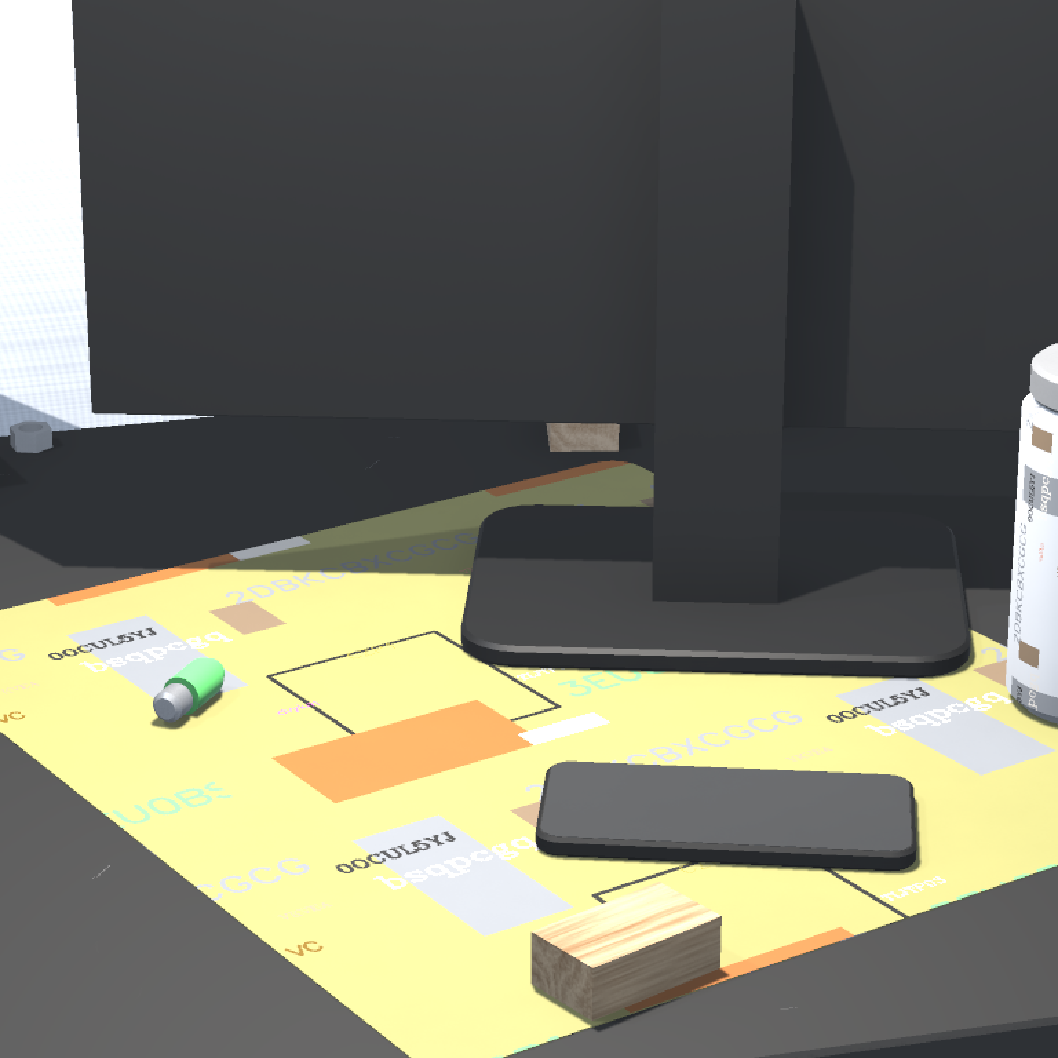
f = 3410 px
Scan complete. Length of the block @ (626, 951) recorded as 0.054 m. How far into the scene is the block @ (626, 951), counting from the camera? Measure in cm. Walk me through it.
True span = 5.4 cm (from the question)
Opposite edges: (536, 986), (718, 915)
Span in pixels = sqrt((718 - 536)^2 + (986 - 915)^2) = 195 px
Distance from the camera = focal length * true span / span in pixels = 3410 * 5.4 / 195 = 94.4 cm
